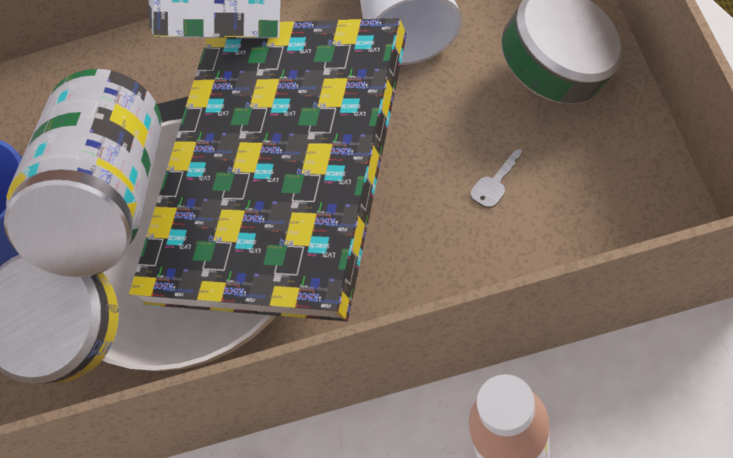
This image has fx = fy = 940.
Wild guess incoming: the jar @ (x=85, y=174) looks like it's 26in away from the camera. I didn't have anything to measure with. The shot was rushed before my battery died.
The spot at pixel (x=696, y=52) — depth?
Maybe 24in.

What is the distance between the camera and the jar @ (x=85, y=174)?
The jar @ (x=85, y=174) sits about 21.5in away.

